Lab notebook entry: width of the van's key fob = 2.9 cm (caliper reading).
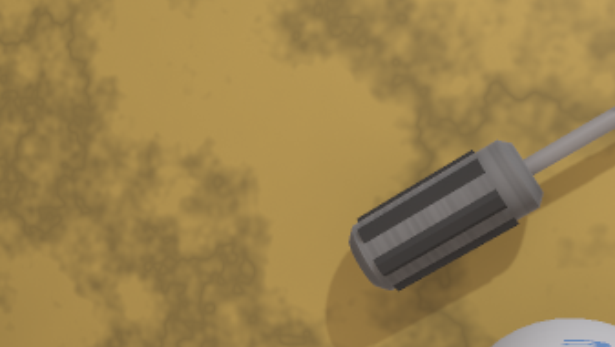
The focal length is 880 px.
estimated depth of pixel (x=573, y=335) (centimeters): 22.2
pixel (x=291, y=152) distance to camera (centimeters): 28.5
